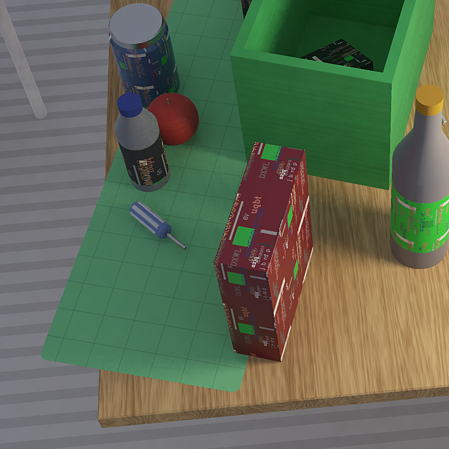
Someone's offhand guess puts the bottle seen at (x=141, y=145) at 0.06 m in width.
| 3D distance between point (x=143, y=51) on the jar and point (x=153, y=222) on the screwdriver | 0.23 m. |
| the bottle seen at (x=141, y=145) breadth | 0.05 m. |
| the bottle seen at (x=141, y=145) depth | 1.39 m. |
